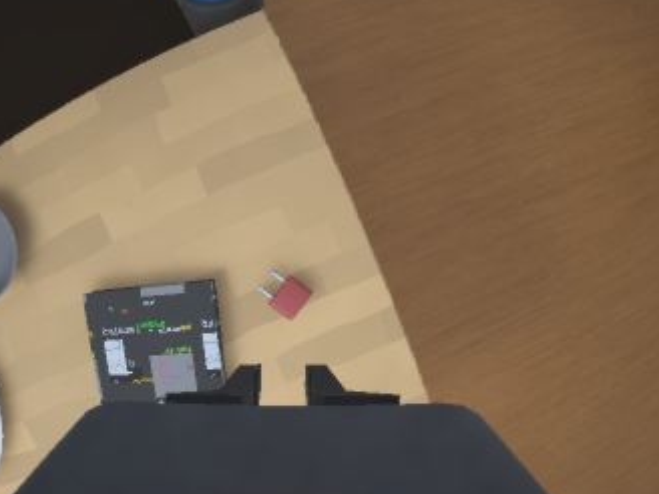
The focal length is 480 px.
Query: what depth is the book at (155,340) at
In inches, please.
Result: 16.7 inches or so.
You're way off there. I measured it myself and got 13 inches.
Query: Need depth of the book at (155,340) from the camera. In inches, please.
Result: You said it's 13 inches.
